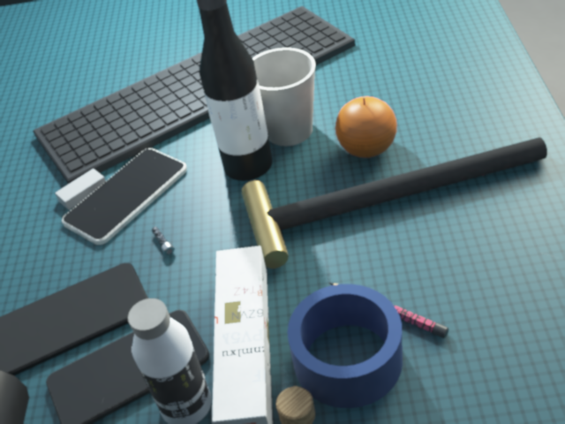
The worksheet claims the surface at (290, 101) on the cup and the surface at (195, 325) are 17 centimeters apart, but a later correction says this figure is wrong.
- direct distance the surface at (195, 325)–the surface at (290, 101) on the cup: 28 centimeters.
